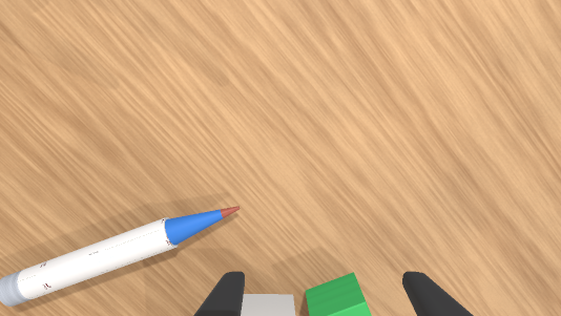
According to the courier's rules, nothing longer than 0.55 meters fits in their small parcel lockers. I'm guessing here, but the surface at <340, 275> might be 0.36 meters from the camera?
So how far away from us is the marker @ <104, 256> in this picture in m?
roughly 0.151 meters
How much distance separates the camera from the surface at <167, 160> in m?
roughly 0.155 meters
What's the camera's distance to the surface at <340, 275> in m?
roughly 0.17 meters
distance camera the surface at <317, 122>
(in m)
roughly 0.153 meters
